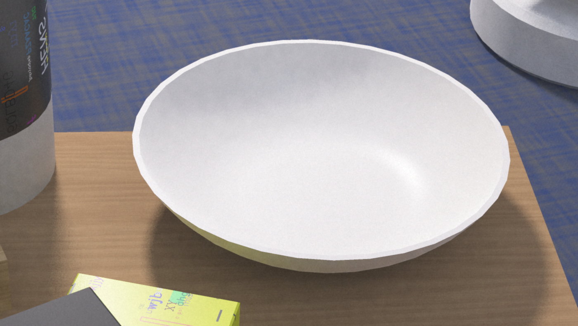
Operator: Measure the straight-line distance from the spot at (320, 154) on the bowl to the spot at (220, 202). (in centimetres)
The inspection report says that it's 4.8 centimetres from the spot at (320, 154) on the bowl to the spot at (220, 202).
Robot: 4.8 centimetres
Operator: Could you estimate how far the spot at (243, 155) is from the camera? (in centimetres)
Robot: 53.2 centimetres
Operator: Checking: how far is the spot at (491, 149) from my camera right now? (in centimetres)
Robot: 50.6 centimetres
